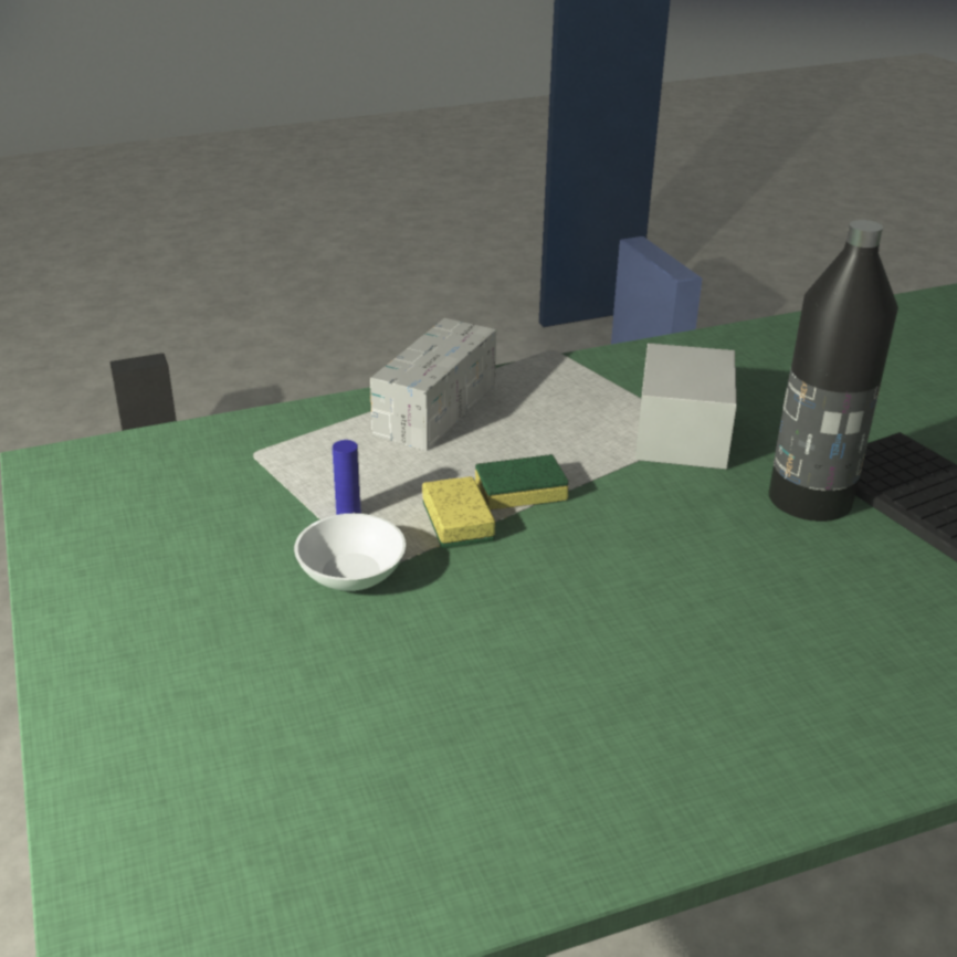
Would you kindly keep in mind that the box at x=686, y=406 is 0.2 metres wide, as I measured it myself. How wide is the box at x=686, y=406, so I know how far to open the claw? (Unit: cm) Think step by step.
True size ≈ 20.0 cm (as stated)
So the width is 20.0 cm.
